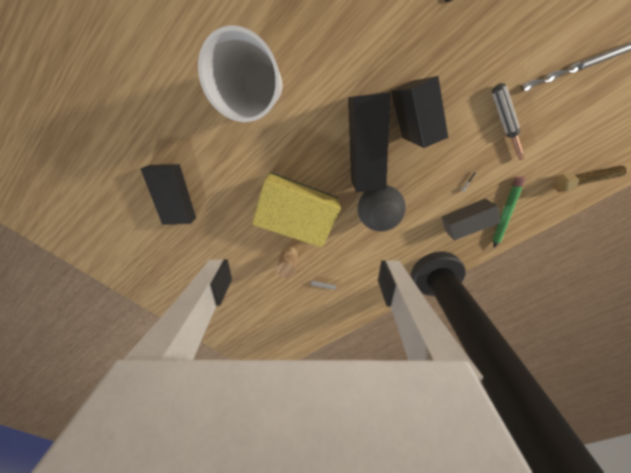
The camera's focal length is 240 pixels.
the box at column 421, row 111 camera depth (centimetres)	24
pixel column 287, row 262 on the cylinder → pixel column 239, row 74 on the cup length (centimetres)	25
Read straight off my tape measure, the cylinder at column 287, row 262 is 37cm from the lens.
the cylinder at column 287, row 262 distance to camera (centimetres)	37
